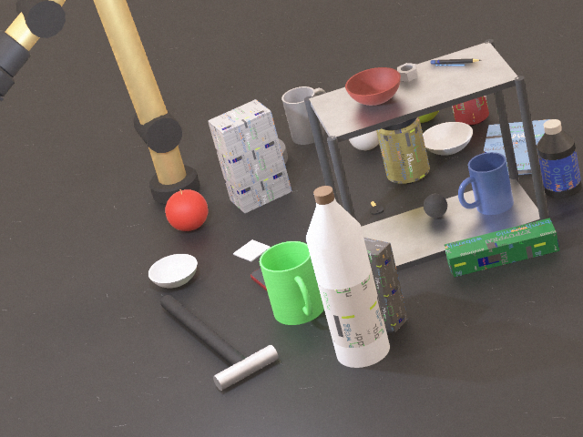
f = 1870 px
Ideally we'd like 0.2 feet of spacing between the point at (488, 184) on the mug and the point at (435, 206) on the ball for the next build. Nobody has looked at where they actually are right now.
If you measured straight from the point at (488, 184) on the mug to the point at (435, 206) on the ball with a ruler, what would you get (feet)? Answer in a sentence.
The distance is about 0.3 feet.
